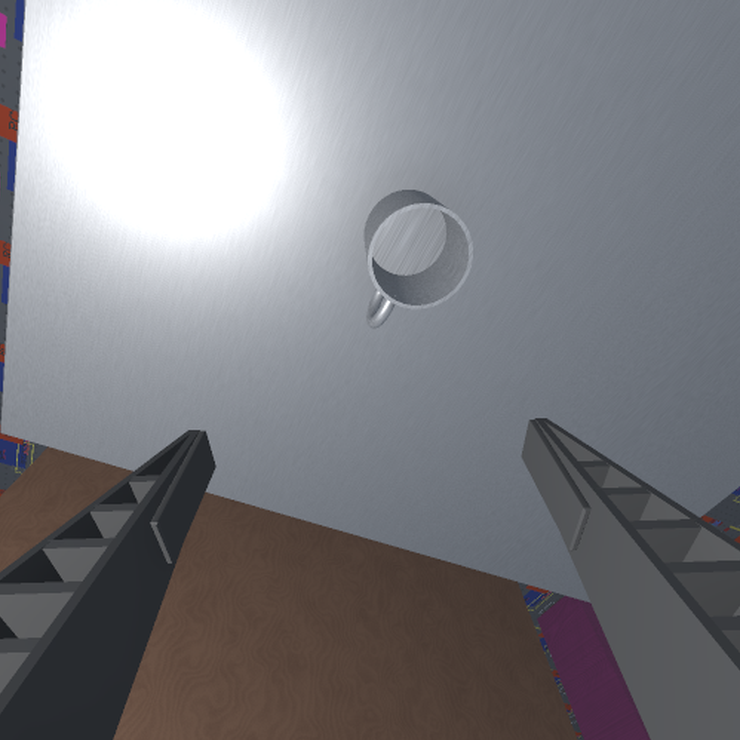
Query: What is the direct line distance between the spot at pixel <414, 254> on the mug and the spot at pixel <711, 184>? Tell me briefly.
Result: About 10.2 inches apart.
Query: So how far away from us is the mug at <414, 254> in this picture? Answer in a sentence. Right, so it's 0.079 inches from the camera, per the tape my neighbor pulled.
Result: I think there's been a mix-up: it looks like 14.4 inches, not 0.079 inches.
